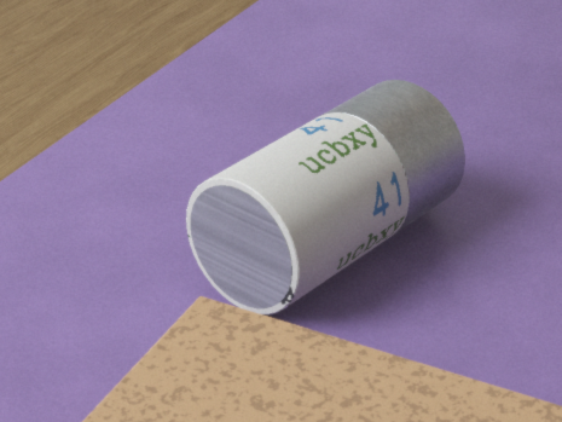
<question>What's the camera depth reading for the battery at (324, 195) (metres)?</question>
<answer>0.266 metres</answer>
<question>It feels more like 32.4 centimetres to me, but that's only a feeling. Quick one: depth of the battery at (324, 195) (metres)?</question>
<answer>0.266 metres</answer>
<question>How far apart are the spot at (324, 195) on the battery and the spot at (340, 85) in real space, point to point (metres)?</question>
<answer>0.088 metres</answer>
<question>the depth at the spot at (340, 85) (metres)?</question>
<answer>0.35 metres</answer>
